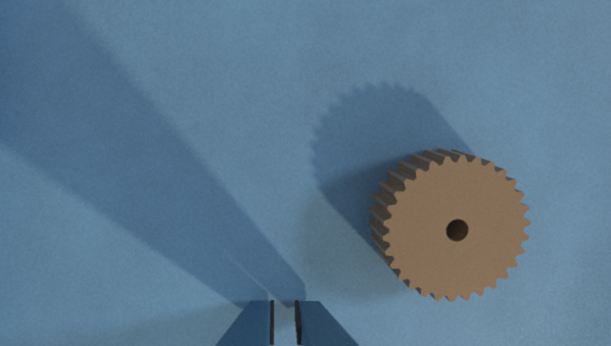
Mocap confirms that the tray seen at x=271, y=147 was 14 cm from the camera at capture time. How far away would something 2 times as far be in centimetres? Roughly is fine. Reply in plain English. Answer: Going by the figure you gave, it's 28 cm.
